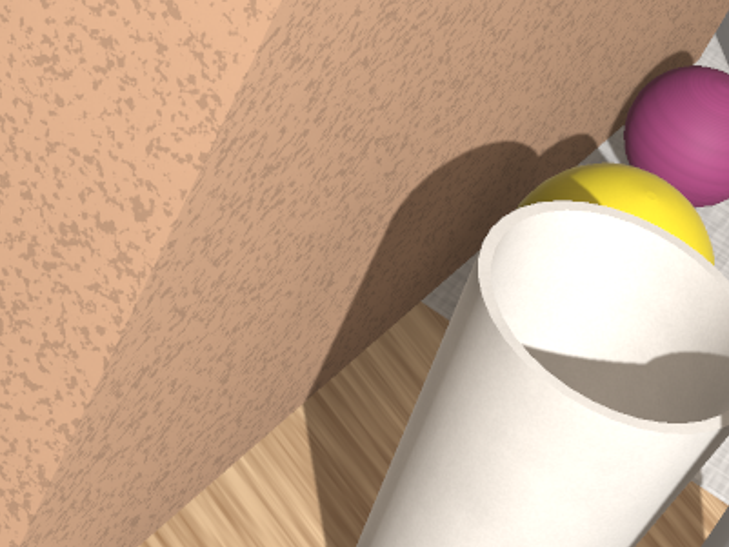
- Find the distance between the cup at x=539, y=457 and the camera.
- 736 millimetres
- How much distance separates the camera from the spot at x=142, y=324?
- 672 millimetres
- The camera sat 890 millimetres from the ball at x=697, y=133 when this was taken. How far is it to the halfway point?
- 445 millimetres
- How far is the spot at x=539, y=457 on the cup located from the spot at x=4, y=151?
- 137 millimetres
